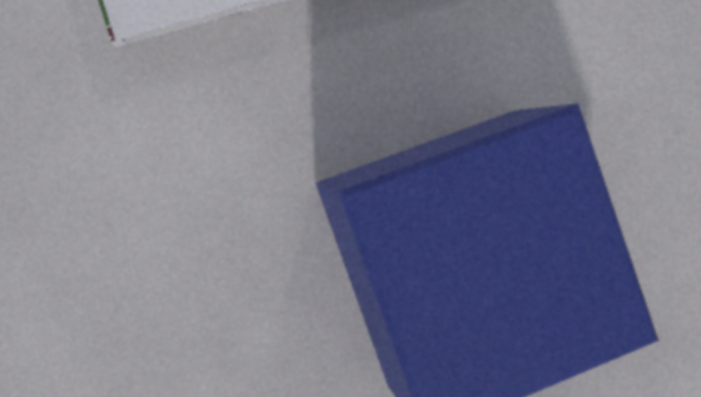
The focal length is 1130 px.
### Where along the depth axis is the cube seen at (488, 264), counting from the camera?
I'd estimate 0.202 m.

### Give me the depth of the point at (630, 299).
About 0.206 m from the camera.

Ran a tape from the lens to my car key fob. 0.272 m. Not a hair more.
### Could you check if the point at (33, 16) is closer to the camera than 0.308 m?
yes

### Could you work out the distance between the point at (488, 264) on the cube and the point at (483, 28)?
Around 0.067 m.

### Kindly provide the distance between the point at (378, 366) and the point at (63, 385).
Around 0.065 m, point to point.

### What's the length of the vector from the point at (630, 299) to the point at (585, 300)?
Around 0.009 m.

